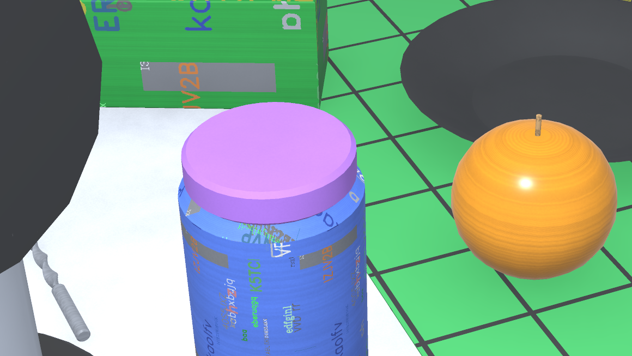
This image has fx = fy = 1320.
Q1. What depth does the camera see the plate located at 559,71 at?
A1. 771 millimeters

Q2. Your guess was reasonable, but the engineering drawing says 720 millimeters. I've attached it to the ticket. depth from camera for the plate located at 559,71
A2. 720 millimeters

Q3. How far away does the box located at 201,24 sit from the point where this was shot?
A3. 678 millimeters

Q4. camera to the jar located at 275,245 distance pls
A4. 456 millimeters

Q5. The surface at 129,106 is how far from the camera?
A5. 710 millimeters

